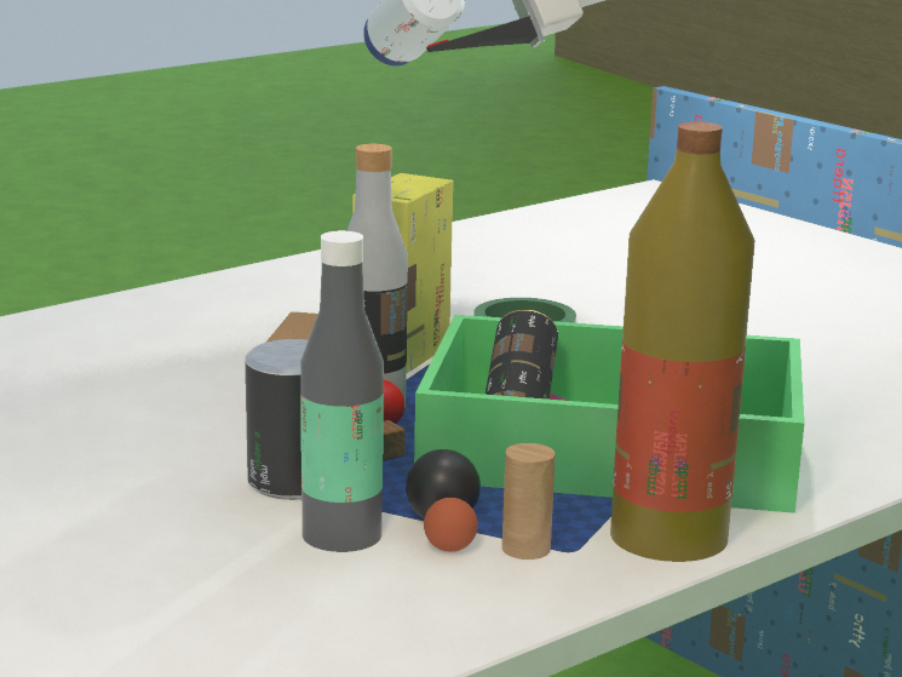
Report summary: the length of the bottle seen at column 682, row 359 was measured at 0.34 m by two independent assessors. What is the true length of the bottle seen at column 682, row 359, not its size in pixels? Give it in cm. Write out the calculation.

Actual size = 34.0 cm, as given
Answer: 34.0 cm
